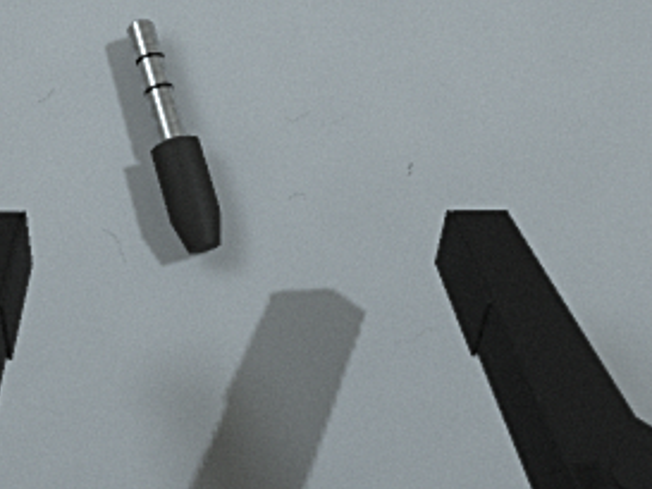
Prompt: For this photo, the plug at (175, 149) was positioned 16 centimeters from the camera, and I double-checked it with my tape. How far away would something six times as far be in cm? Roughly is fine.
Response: 96

